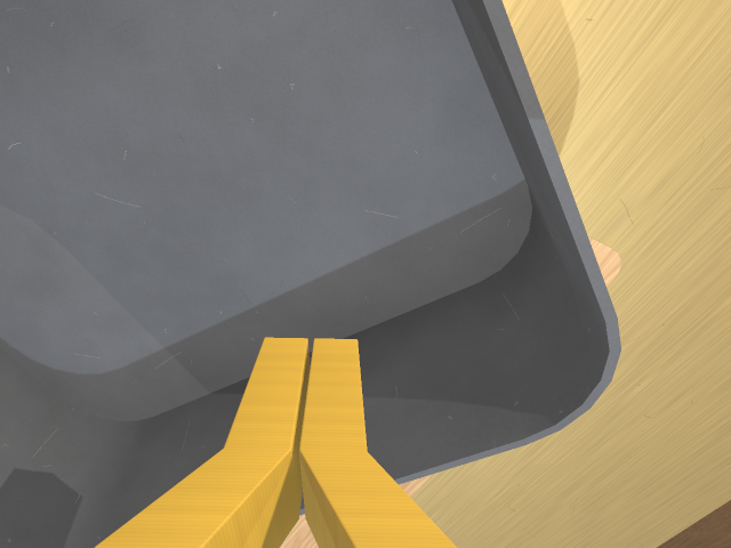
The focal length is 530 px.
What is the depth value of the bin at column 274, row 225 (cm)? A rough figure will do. Roughly 22 centimetres.
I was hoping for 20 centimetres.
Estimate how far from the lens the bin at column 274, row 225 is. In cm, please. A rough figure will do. 22 centimetres.
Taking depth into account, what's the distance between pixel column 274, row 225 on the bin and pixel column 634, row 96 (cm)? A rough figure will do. About 14 centimetres, straight-line.
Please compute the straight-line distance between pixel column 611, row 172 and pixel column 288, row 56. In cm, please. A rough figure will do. About 13 centimetres.
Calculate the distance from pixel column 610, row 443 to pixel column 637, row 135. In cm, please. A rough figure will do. It comes to 18 centimetres.
